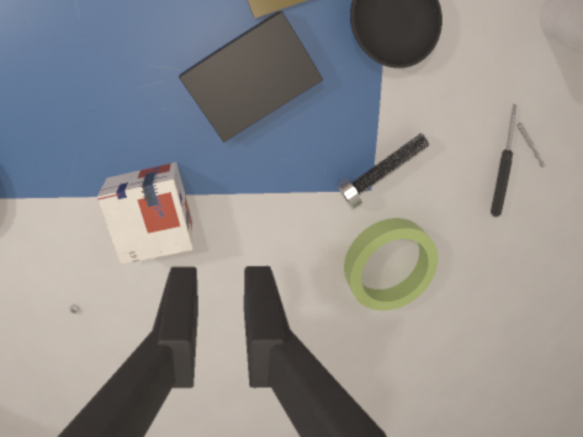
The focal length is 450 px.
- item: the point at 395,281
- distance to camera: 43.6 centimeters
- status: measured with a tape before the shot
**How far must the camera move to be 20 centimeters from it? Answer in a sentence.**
Going by the figure you gave, it's 23.6 centimeters.

